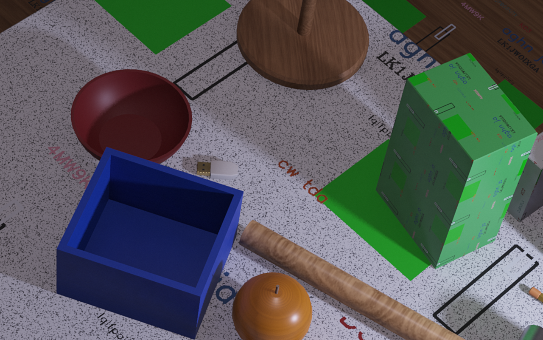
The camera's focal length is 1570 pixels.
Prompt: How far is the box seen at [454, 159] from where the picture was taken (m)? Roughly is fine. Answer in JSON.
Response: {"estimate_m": 1.3}

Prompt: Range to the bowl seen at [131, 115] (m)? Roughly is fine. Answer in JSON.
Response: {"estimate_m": 1.4}

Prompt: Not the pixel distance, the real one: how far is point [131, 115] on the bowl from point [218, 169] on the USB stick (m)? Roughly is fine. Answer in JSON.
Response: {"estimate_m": 0.1}

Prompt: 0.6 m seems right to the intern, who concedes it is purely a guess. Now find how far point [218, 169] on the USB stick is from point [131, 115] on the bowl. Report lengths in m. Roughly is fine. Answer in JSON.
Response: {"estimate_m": 0.1}

